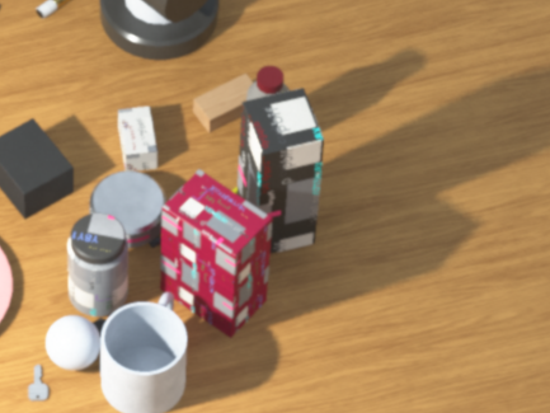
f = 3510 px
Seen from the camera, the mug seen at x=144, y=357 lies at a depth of 3.78 metres.
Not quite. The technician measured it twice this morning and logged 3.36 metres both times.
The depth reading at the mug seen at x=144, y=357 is 3.36 metres.
